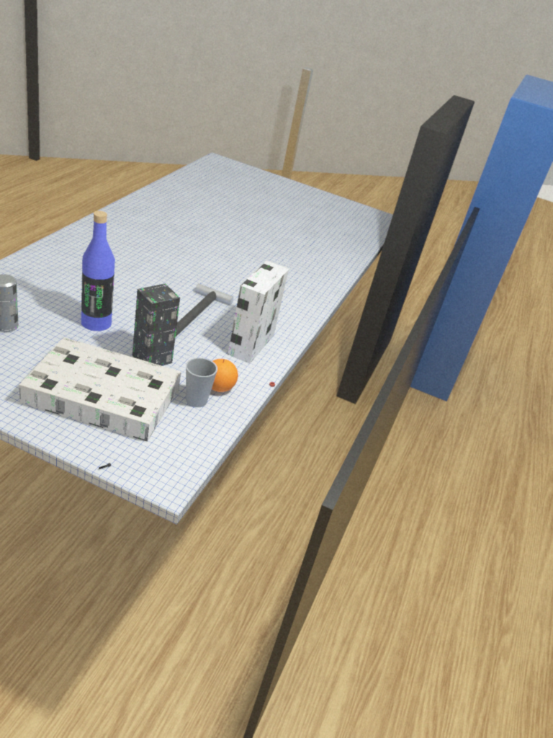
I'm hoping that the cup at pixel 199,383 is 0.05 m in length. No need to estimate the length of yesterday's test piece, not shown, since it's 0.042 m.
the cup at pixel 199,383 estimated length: 0.11 m.
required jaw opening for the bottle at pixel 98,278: 0.07 m.
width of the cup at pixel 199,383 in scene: 0.06 m.
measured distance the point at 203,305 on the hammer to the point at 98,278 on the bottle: 0.33 m.
